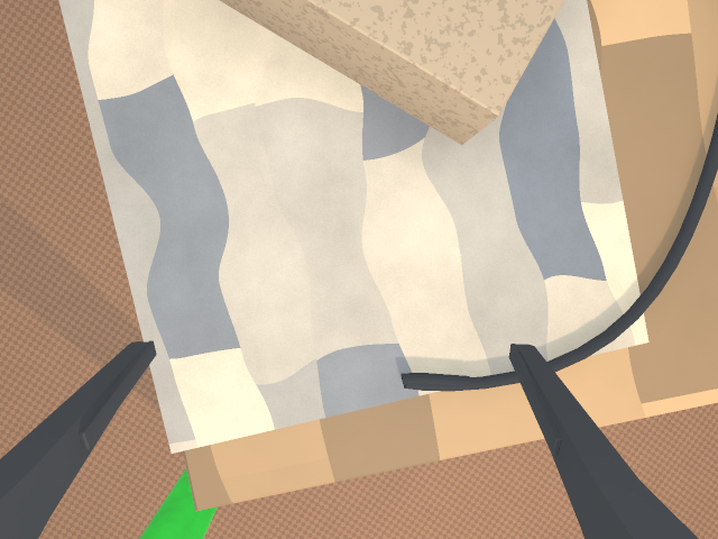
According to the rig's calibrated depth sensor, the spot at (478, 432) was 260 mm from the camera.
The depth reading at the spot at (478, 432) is 260 mm.
